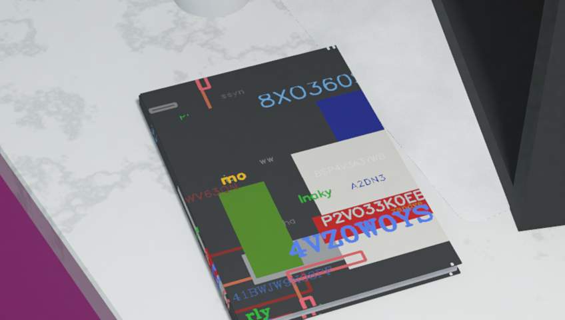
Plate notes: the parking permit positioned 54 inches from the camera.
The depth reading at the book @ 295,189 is 33 inches.
